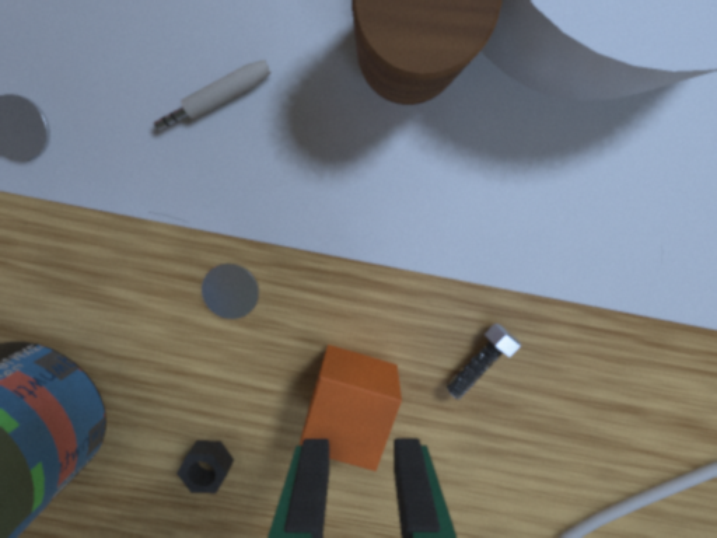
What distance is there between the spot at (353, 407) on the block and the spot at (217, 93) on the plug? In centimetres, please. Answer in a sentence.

The direct distance between the spot at (353, 407) on the block and the spot at (217, 93) on the plug works out to 12.2 cm.

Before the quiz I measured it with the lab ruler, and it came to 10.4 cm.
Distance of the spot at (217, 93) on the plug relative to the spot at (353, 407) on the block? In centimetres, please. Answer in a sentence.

Between the spot at (353, 407) on the block and the spot at (217, 93) on the plug, the distance is 10.4 cm.

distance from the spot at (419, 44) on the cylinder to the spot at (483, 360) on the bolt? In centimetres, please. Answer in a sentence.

A straight line from the spot at (419, 44) on the cylinder to the spot at (483, 360) on the bolt would be 10 cm long.

